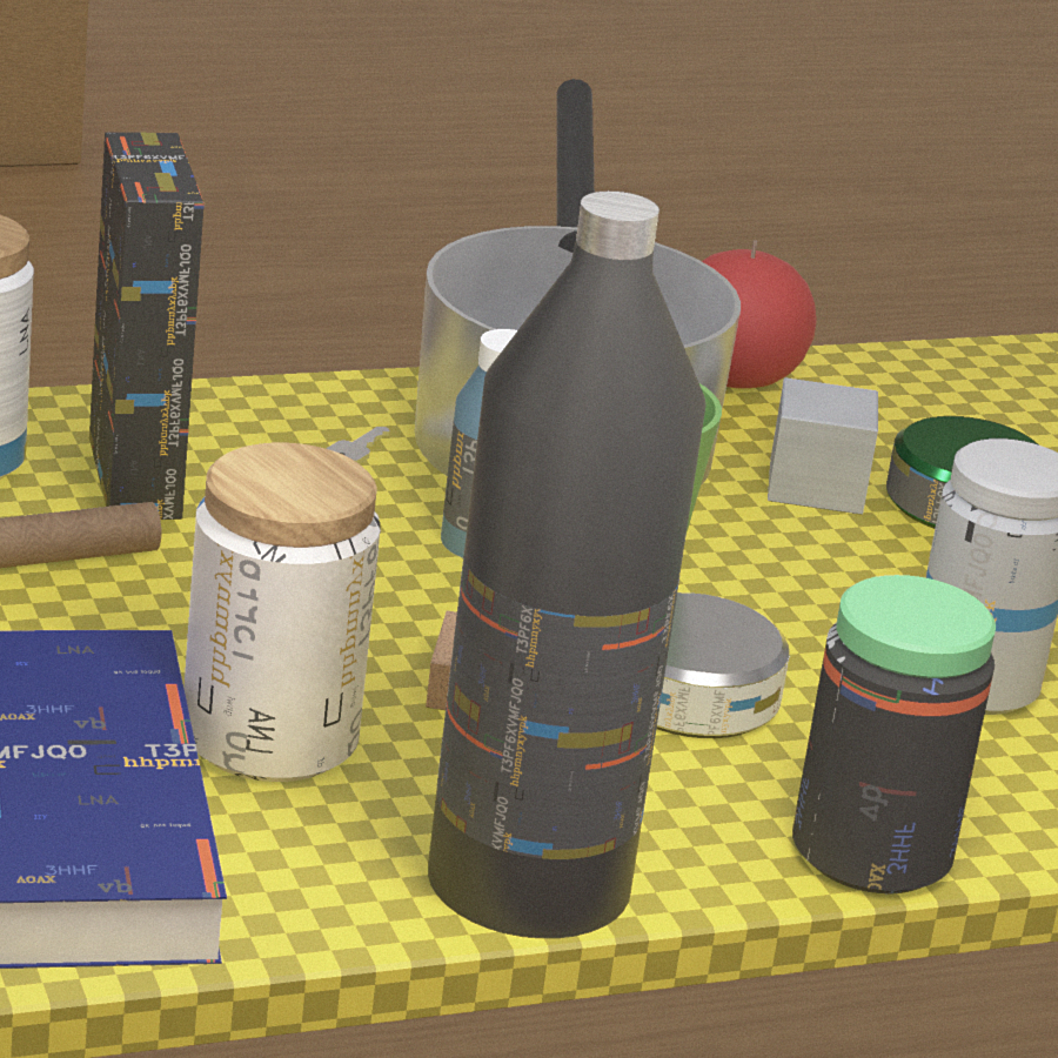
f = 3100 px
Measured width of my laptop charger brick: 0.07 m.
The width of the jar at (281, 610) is 0.08 m.
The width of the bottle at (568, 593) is 0.09 m.
